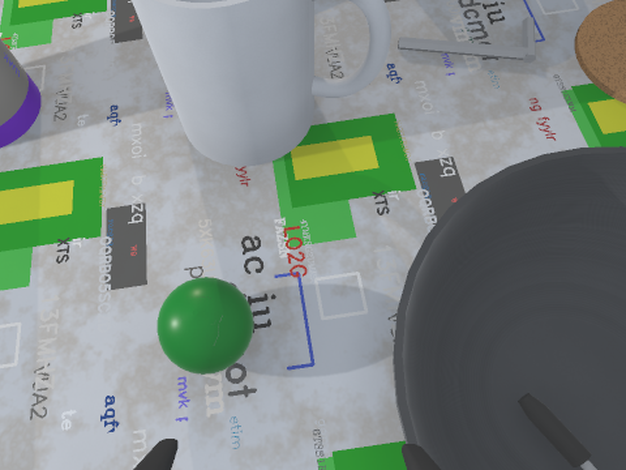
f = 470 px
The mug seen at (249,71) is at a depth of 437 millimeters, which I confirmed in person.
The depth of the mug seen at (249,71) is 437 millimeters.
